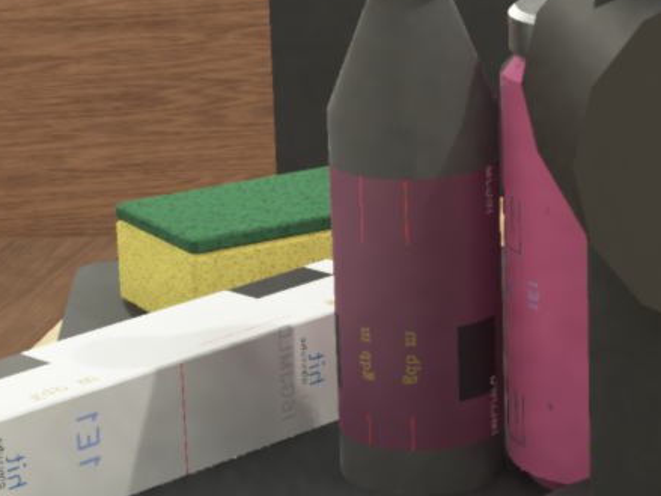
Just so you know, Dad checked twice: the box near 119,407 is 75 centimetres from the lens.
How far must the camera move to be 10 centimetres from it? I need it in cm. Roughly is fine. 65
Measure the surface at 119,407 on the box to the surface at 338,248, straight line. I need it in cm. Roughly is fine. 8
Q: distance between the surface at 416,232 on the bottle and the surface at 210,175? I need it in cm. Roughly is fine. 319
